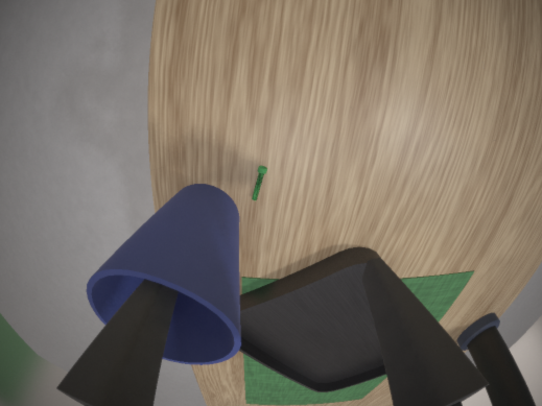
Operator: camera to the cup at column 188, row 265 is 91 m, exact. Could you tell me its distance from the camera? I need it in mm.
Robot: 91 m can't be right. It looks like about 91 millimeters.
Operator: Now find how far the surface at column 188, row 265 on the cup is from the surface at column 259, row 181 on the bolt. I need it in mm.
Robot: Just about 86 millimeters.
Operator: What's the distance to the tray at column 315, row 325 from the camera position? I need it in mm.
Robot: The depth is 244 millimeters.
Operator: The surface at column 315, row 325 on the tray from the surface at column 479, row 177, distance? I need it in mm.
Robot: About 221 millimeters, straight-line.
